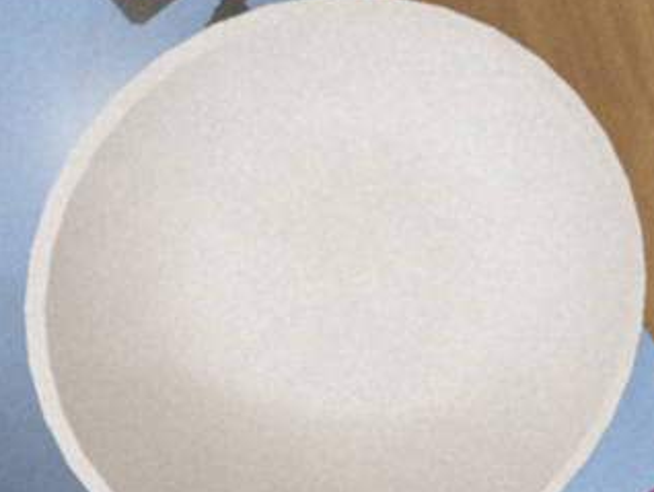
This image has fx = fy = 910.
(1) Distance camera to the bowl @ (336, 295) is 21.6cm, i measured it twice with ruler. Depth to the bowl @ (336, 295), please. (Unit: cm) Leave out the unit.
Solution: 21.6
